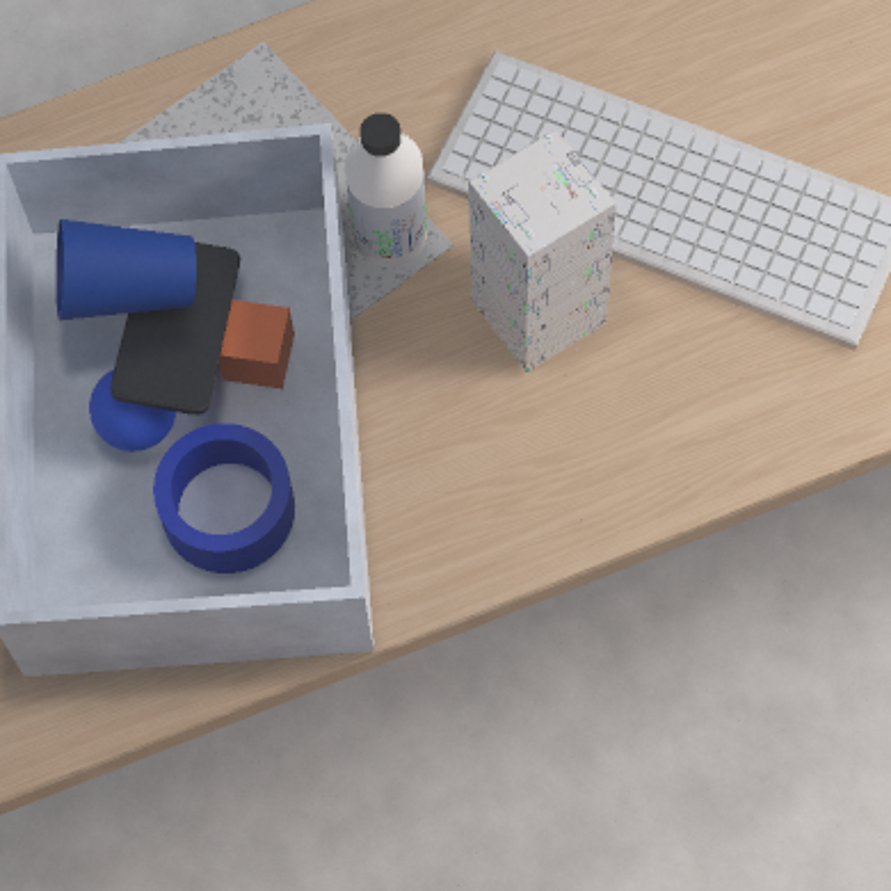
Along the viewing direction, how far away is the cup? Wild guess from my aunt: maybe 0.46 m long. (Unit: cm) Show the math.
Actual span ≈ 10.5 cm
Endpoints: (55, 269), (195, 269)
Apparent span = 195 - 55 = 140 px
Focal length ≈ 2380 px
Distance = focal length · actual span / apparent span = 2380 · 10.5 / 140 = 178.5 cm
